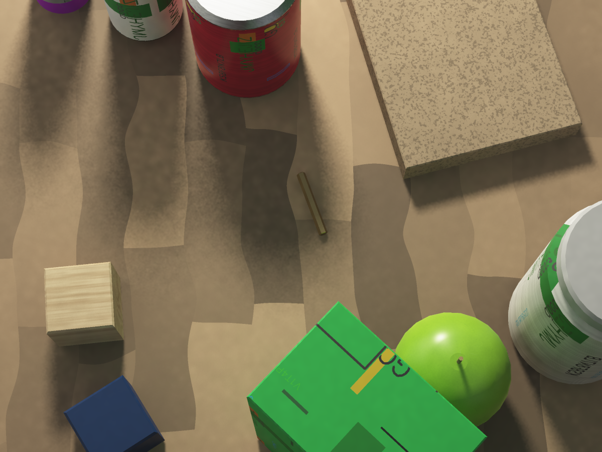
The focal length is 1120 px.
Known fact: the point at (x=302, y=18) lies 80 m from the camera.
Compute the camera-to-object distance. That 80 m doesn't fit this picture. I'd estimate 80.4cm.
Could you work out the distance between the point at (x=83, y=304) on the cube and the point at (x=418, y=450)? 25.3cm
